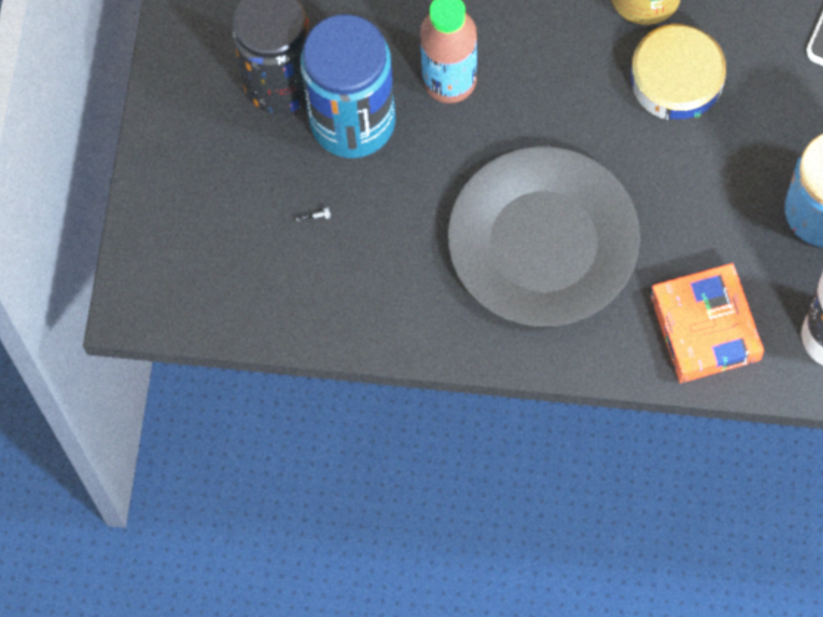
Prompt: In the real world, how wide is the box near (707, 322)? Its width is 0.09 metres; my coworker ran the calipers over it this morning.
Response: 0.09 metres wide.

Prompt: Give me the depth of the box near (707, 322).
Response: 2.56 metres.

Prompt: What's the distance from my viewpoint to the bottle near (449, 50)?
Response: Depth: 2.57 metres.

